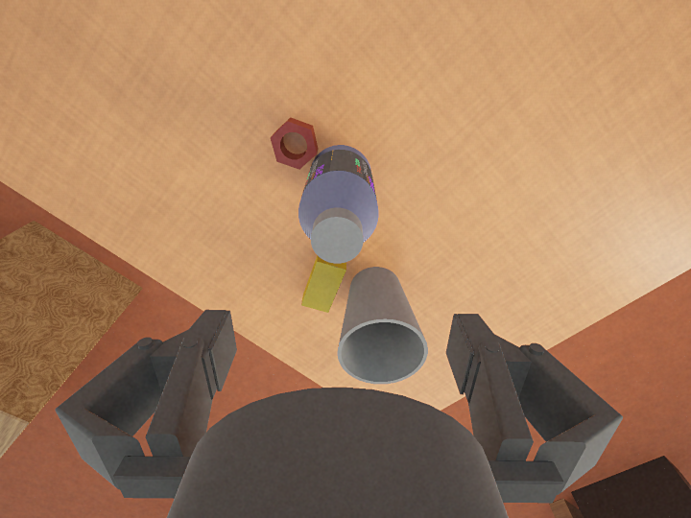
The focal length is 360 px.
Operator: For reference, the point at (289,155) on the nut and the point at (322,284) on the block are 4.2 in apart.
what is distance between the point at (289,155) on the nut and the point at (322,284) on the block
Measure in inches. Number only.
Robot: 4.2
